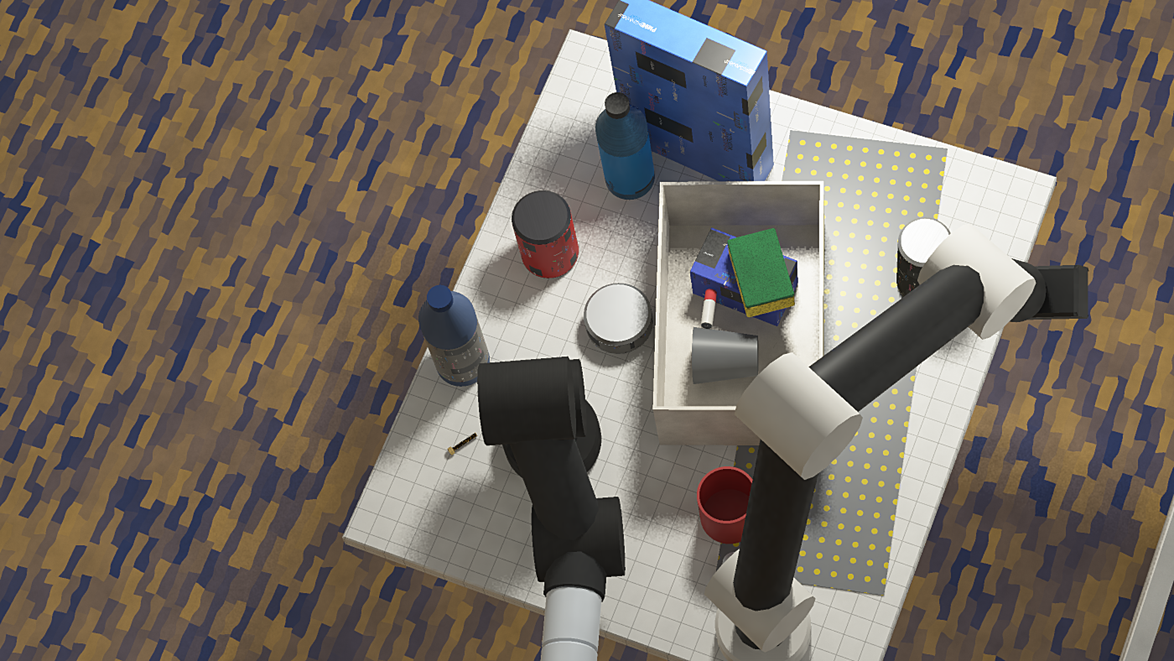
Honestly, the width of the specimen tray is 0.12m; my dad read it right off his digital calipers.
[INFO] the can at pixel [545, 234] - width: 0.07m
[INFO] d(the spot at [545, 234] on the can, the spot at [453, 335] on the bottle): 0.19m
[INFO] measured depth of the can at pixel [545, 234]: 3.18m
